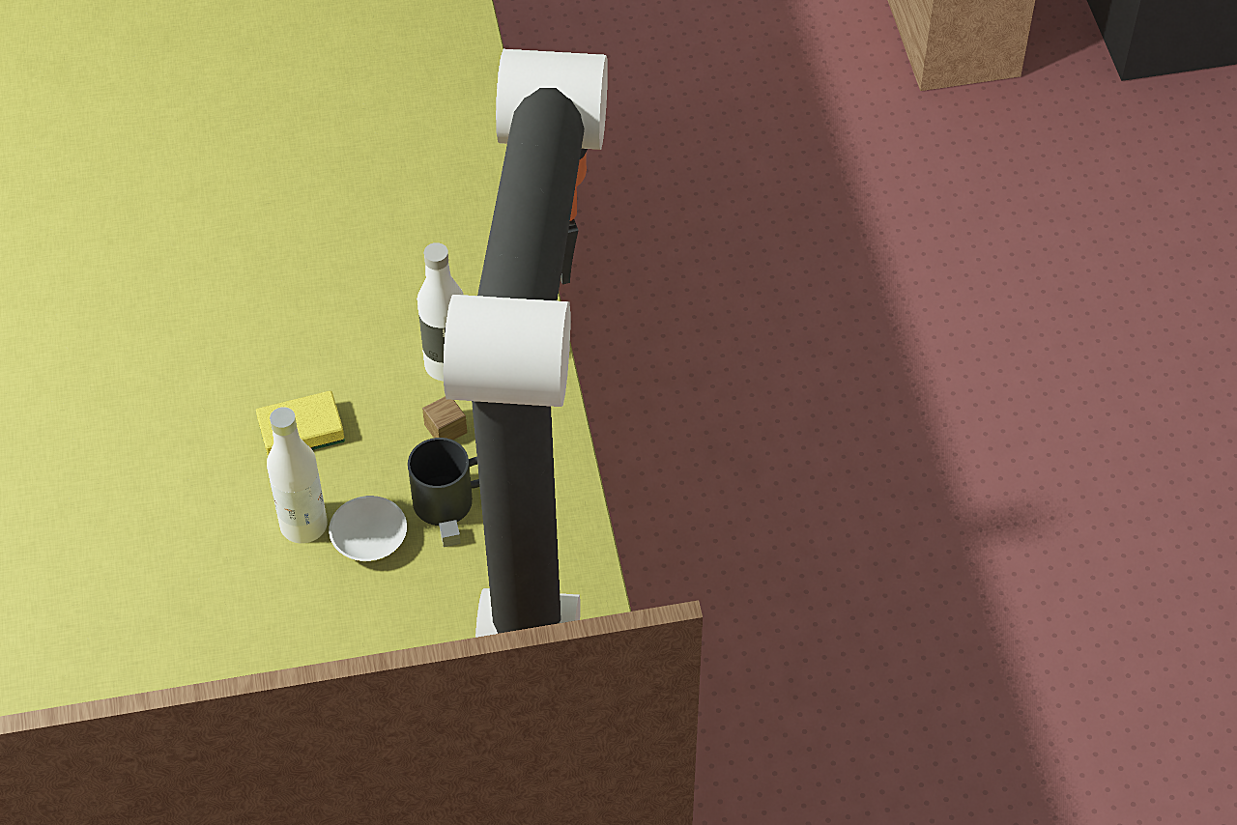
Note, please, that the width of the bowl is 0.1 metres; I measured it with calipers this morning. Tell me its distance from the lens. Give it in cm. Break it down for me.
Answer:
Physical span ≈ 10.0 cm (your figure)
Edges: (330, 528), (406, 528)
Span in pixels = 406 - 330 = 76 px
Focal length ≈ 2410 px
Distance = focal length × physical span / span in pixels = 2410 × 10.0 / 76 = 317.1 cm
